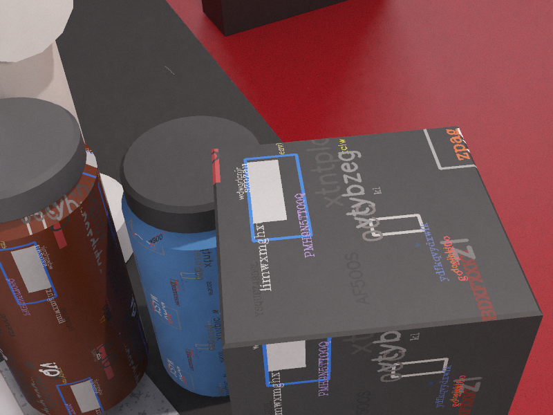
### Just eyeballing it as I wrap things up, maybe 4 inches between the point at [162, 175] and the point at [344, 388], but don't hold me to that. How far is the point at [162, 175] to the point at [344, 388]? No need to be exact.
Around 6 inches

